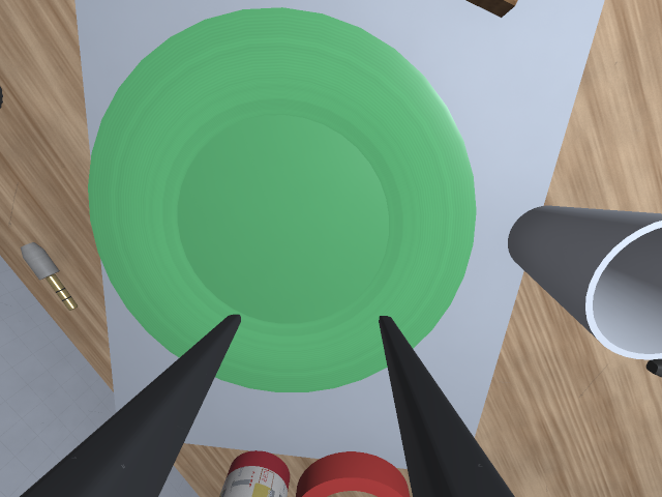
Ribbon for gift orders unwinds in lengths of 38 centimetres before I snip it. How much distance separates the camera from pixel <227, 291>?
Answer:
24.3 centimetres
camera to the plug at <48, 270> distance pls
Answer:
23.8 centimetres
